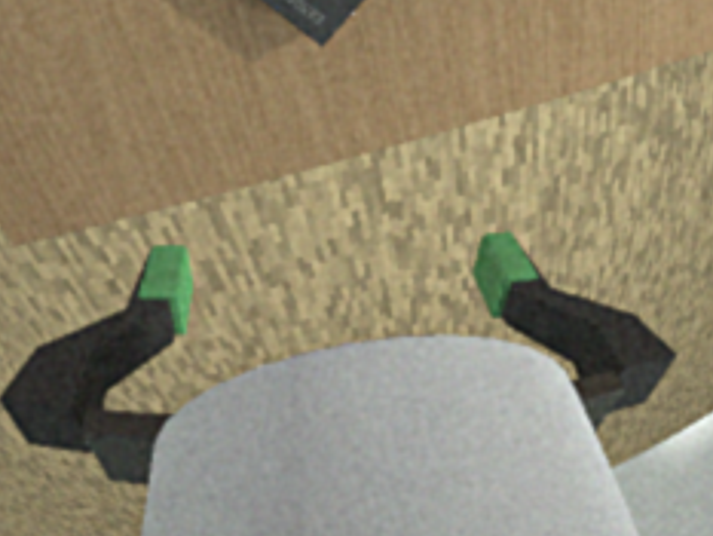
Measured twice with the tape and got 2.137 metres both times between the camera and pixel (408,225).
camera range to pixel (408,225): 2.137 metres
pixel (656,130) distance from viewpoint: 2.131 metres
